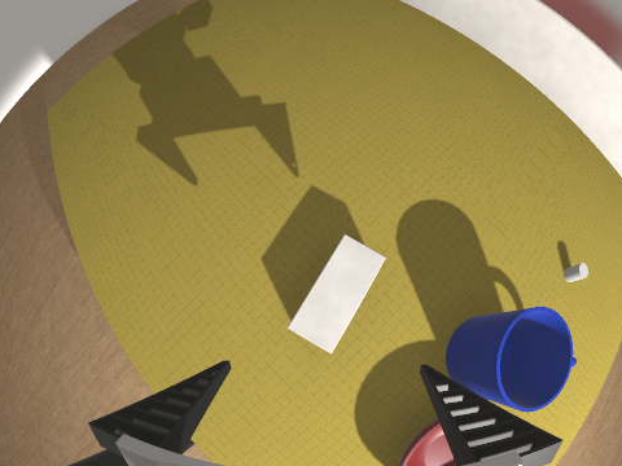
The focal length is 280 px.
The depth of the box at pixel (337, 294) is 216 millimeters.
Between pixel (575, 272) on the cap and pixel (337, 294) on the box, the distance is 294 millimeters.
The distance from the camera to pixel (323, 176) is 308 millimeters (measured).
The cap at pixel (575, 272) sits 231 millimeters from the camera.
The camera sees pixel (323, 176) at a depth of 308 millimeters.
